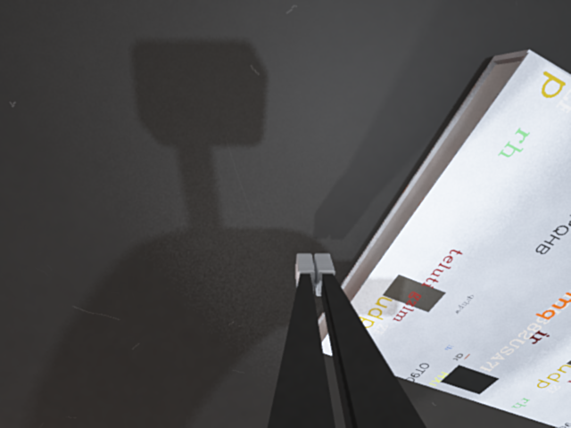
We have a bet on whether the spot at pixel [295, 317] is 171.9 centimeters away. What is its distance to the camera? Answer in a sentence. The depth is 9.1 centimeters.
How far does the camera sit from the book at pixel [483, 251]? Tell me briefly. Around 11.8 centimeters.
